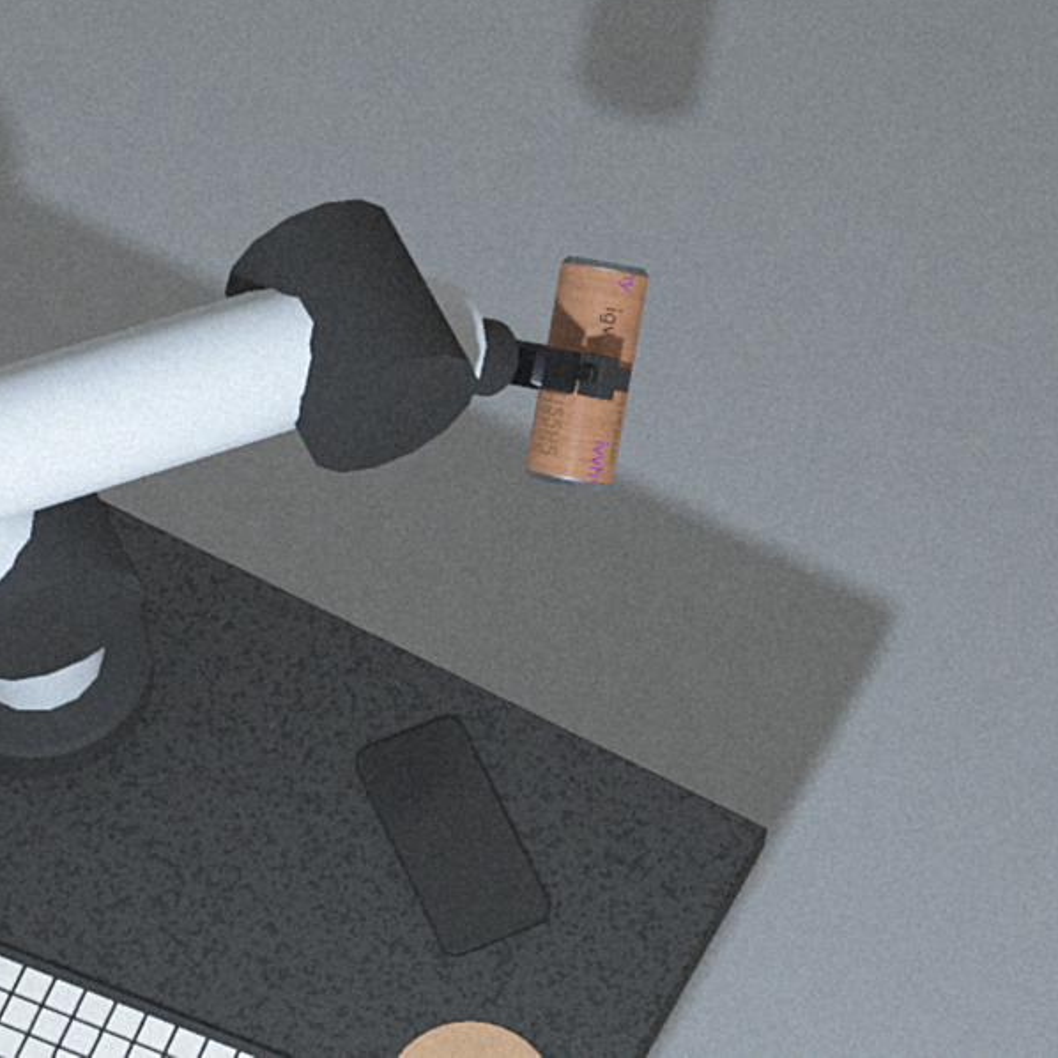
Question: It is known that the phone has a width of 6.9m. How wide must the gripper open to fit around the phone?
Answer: I think there's been a mix-up: it looks like 0.07m, not 6.9m.

